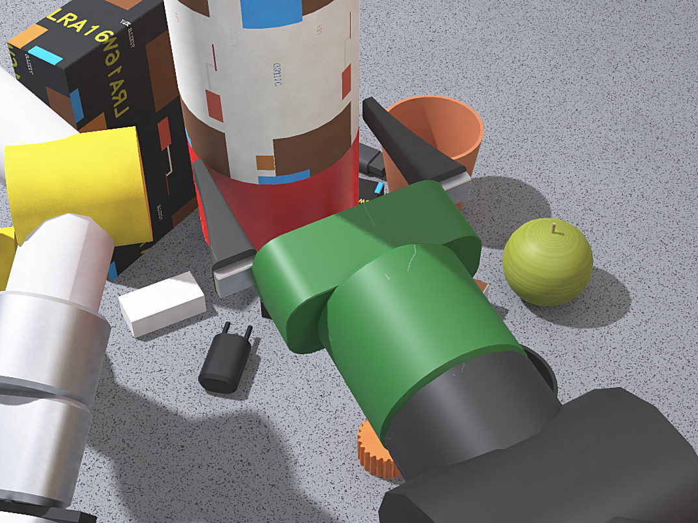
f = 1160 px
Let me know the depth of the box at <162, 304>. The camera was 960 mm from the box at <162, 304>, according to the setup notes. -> 960 mm.
